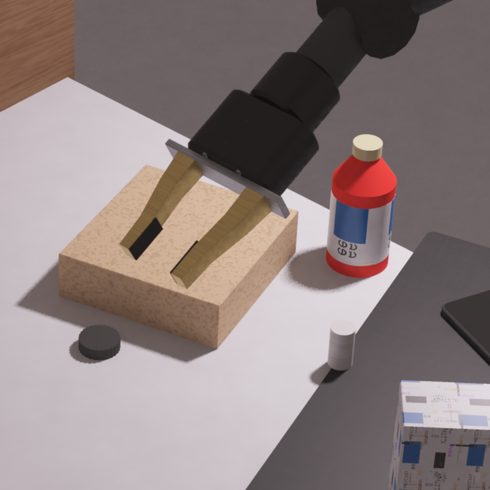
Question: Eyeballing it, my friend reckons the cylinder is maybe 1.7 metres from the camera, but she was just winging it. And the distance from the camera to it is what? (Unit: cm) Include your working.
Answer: True size ≈ 5.0 cm
Opposite edges: (339, 370), (343, 319)
Size in the image = √((343 - 339)² + (370 - 319)²) = 51 px
Focal length ≈ 2090 px
Depth = focal length · true size / size in the image = 2090 · 5.0 / 51 = 204.9 cm
